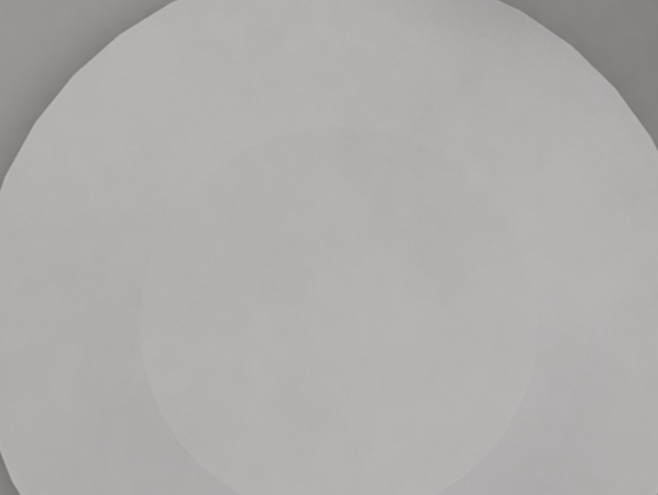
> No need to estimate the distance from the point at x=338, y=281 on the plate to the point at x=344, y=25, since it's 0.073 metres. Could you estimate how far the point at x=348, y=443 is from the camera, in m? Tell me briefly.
It's 0.508 metres away.
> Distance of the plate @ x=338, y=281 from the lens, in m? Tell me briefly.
The camera is 0.518 metres from the plate @ x=338, y=281.
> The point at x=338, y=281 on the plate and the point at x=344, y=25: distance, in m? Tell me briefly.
0.073 metres
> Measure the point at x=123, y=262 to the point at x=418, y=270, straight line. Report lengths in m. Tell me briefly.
0.083 metres
